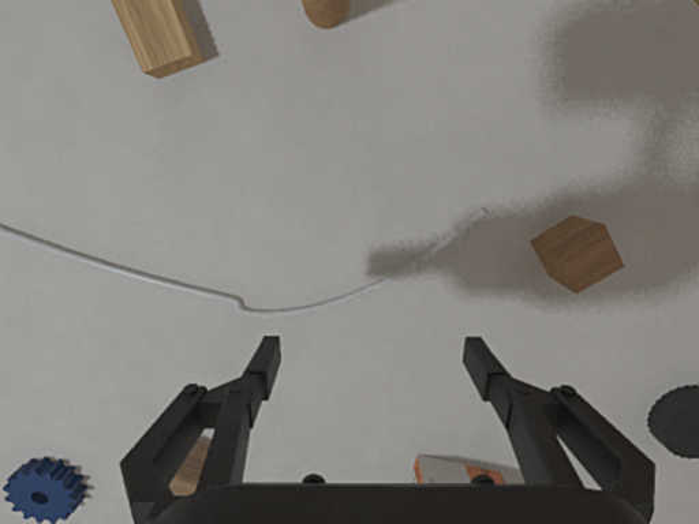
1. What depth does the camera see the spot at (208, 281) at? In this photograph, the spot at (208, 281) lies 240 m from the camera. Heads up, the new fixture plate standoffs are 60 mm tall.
Roughly 240 mm. The 240 m figure must have the wrong number or unit.
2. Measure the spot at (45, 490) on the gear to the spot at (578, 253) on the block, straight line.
409 mm
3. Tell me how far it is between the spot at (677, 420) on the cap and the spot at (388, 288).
230 mm
